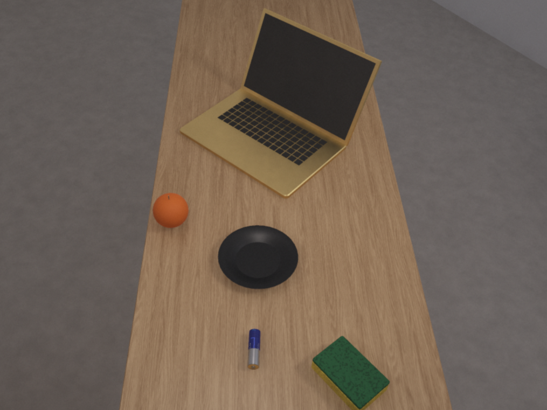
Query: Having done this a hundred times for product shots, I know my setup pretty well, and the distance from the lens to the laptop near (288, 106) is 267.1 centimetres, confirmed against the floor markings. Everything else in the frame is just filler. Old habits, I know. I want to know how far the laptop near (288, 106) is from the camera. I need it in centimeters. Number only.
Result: 267.1
